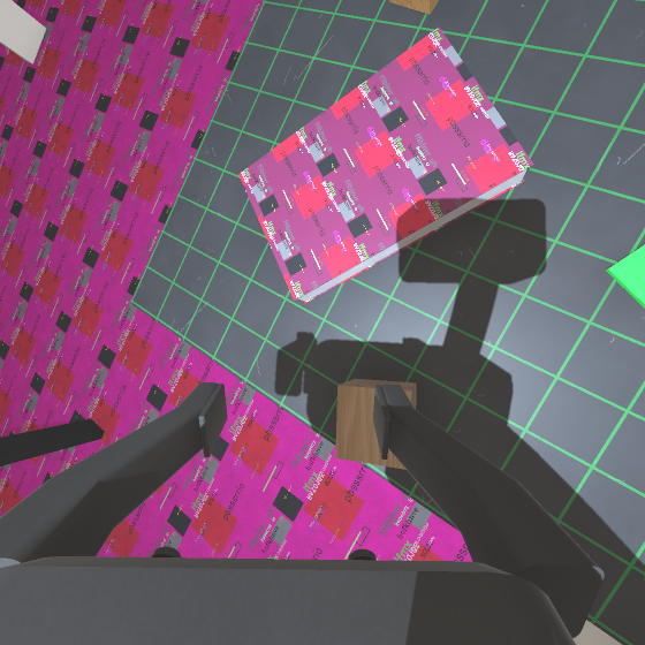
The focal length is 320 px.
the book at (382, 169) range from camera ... 266 millimetres.
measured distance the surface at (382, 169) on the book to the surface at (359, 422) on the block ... 201 millimetres.
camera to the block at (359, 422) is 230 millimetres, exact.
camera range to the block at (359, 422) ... 230 millimetres.
